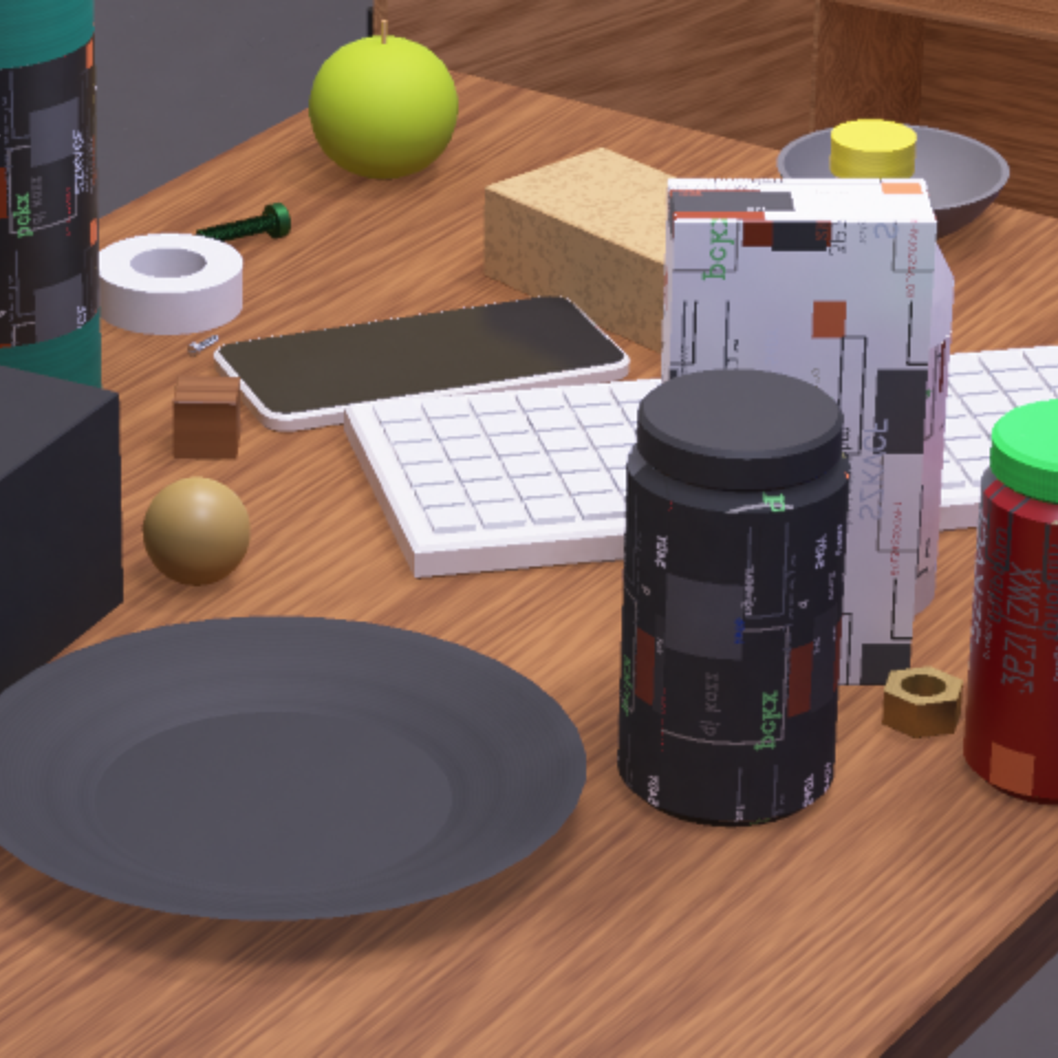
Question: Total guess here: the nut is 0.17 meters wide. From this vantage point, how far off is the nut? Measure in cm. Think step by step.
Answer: Actual size: about 2.7 cm
Edges: (884, 698), (960, 705)
Size in pixels = sqrt((960 - 884)^2 + (705 - 698)^2) = 76 px
Focal length: about 4950 px
Distance from the camera = focal length * actual size / size in pixels = 4950 * 2.7 / 76 = 175.9 cm
